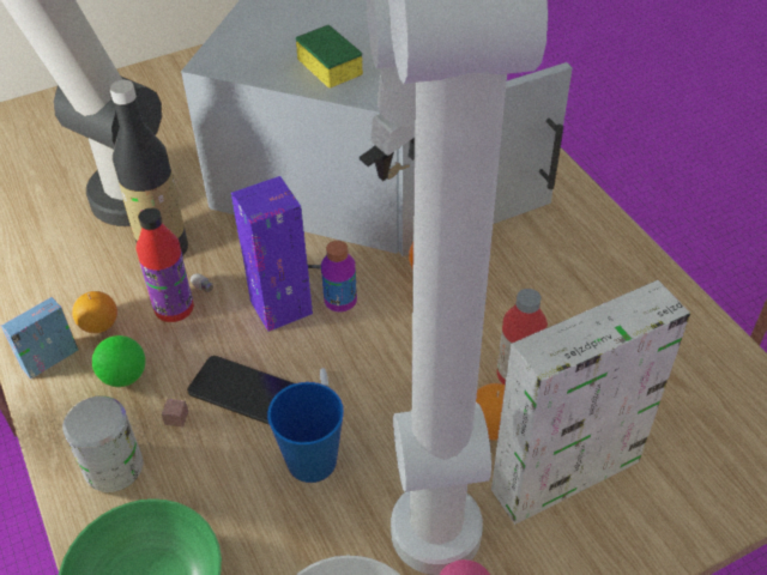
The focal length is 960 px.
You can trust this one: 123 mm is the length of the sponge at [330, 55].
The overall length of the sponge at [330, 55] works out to 123 mm.
